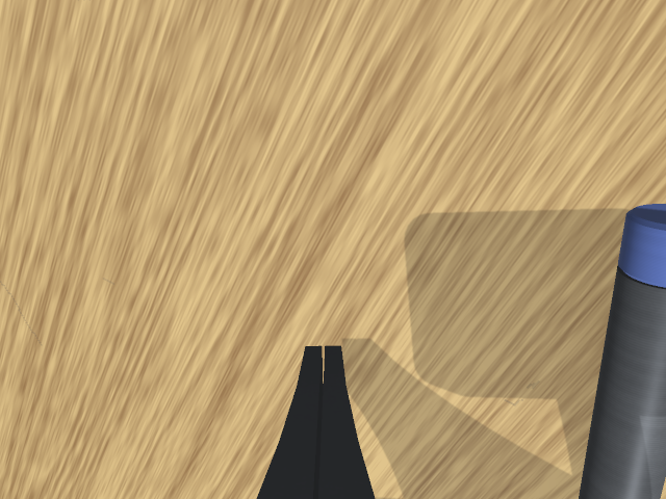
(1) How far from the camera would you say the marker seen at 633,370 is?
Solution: Looks like 10.8 cm.
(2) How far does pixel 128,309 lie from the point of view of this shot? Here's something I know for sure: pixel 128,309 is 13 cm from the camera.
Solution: That's 13 cm.
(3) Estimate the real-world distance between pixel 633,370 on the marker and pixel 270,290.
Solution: I get 8.4 cm.
